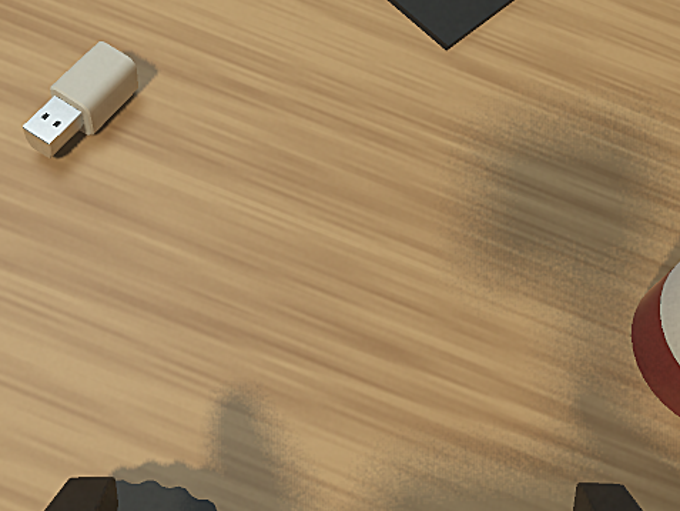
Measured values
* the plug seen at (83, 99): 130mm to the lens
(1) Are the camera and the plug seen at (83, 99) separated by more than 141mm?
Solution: no
